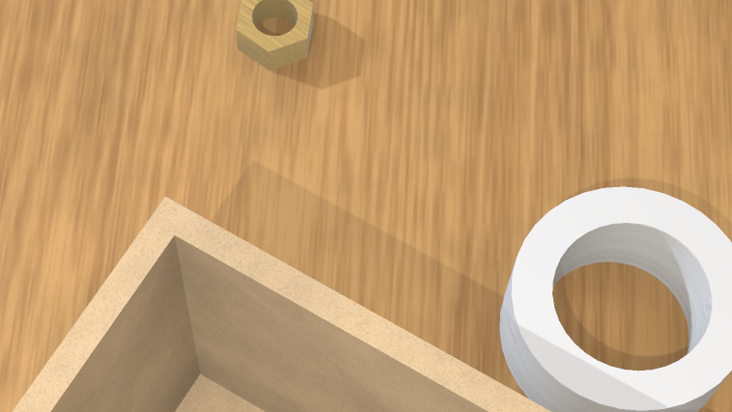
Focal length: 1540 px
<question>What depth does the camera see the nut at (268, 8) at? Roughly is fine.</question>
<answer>0.84 m.</answer>
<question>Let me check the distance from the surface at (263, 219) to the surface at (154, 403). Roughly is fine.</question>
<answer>0.13 m.</answer>
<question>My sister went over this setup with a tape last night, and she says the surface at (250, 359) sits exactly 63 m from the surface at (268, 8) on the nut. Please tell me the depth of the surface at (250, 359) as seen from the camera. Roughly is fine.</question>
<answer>0.69 m.</answer>
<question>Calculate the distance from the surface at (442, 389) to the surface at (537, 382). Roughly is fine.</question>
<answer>0.16 m.</answer>
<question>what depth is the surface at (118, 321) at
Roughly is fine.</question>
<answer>0.6 m.</answer>
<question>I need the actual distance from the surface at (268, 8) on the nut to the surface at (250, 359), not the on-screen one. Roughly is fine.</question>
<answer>Roughly 0.23 m. The 63 m figure must have the wrong number or unit.</answer>
